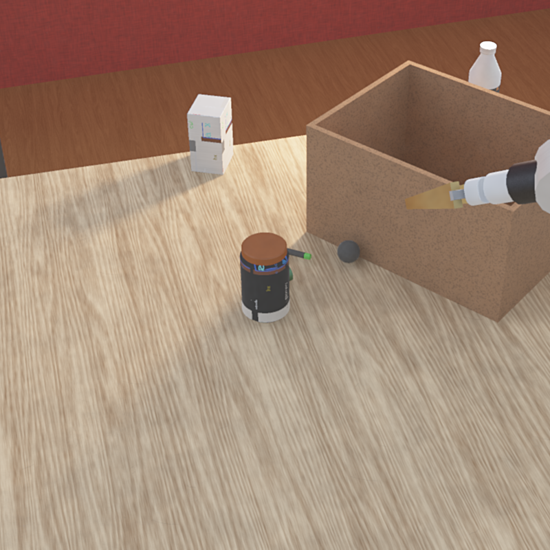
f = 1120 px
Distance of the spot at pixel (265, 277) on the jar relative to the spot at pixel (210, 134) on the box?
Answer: About 0.46 metres.
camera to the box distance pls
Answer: About 2.1 metres.
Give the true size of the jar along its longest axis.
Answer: About 0.14 metres.
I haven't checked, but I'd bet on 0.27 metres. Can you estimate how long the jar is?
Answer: About 0.14 metres.
